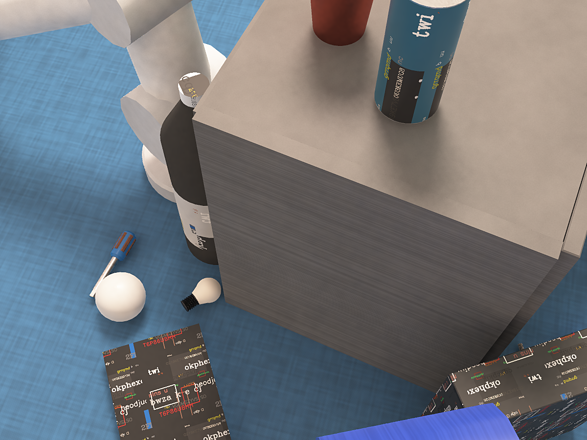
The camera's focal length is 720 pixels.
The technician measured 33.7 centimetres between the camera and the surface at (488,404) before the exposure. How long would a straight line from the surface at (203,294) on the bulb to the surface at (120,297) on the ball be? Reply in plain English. It comes to 7.3 centimetres.
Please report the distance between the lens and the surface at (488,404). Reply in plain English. No need to estimate: it's 33.7 centimetres.
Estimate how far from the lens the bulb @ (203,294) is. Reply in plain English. 65.5 centimetres.
